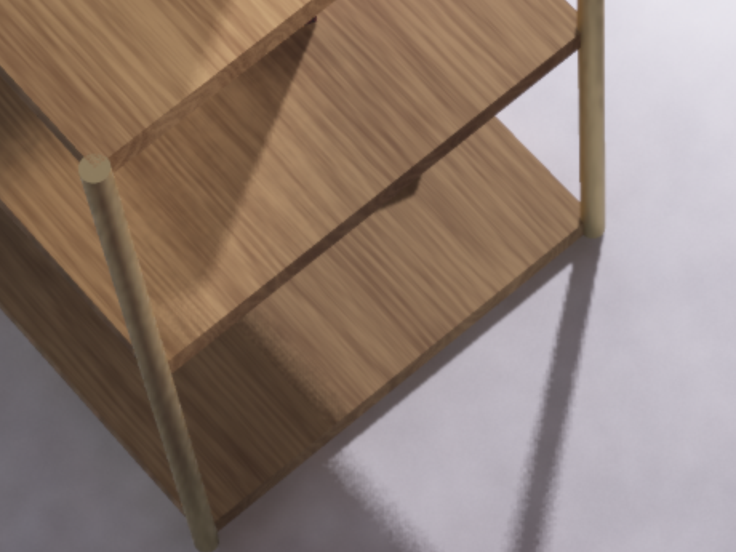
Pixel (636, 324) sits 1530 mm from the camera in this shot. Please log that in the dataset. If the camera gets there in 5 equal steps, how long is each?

306 mm.

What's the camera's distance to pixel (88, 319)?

About 1532 mm.

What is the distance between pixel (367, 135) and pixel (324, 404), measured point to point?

About 179 mm.

